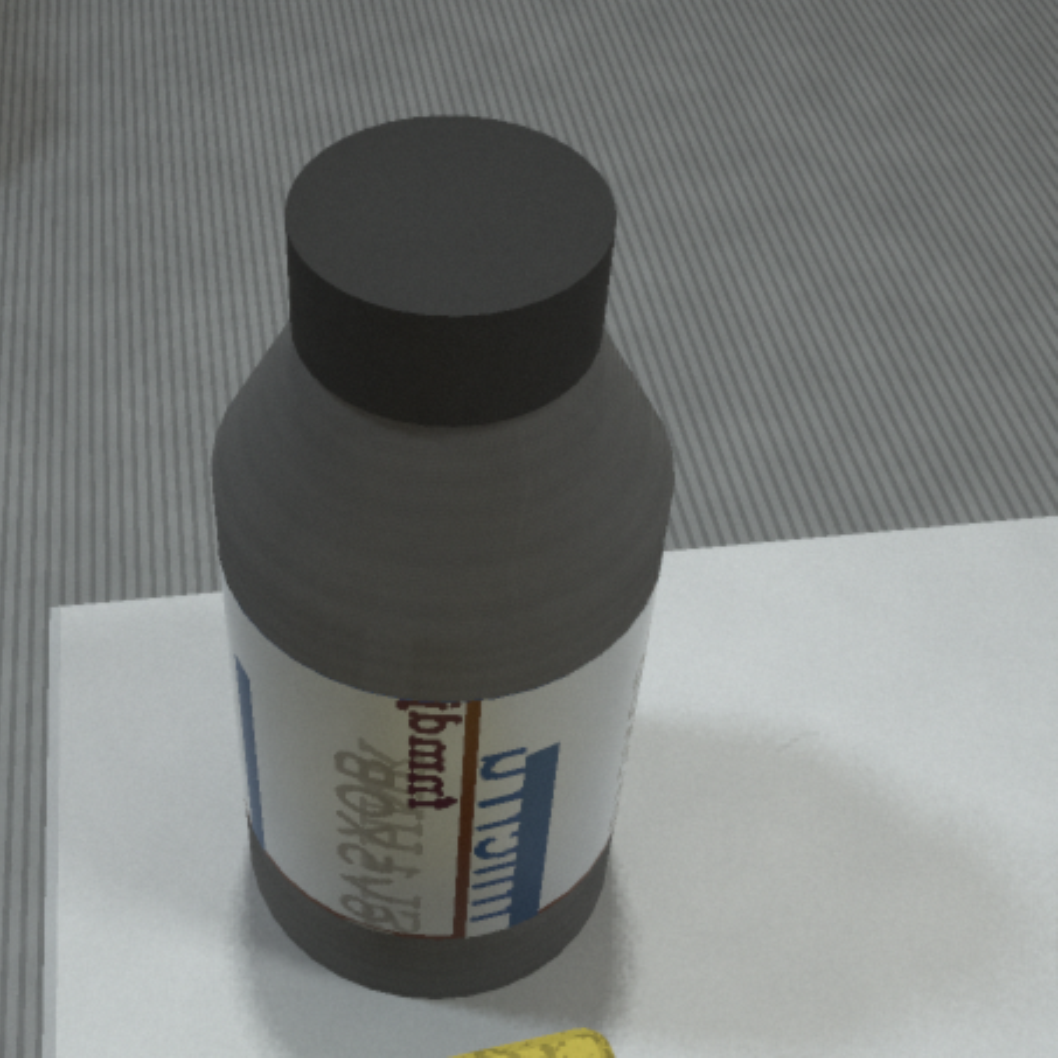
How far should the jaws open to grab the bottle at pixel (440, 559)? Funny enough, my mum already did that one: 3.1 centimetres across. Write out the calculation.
Real span = 3.1 cm (as stated)
There's nothing to calculate: the width is 3.1 cm.
